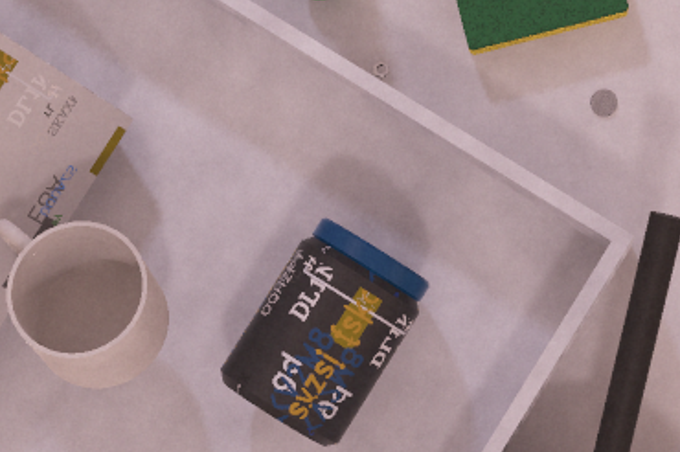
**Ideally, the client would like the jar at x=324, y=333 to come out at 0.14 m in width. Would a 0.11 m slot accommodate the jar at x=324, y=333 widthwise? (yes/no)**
yes

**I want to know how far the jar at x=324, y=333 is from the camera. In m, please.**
1.59

